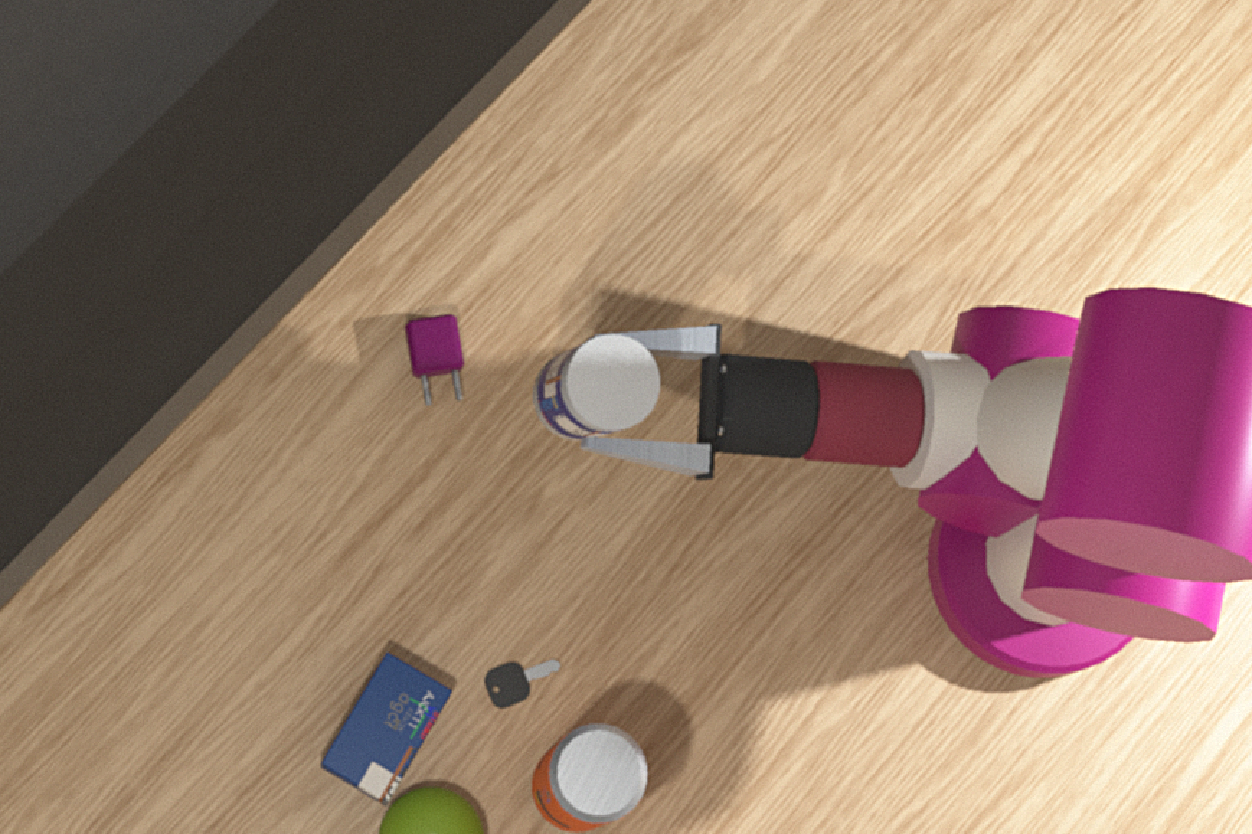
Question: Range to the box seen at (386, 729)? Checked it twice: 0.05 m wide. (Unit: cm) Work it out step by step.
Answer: Actual span ≈ 5.0 cm (given)
Edge pixels: (354, 709), (419, 748)
Apparent span = √((419 − 354)² + (748 − 709)²) = 76 px
Focal length ≈ 2470 px
Depth = focal length × actual span ÷ apparent span = 2470 × 5.0 ÷ 76 = 162.5 cm
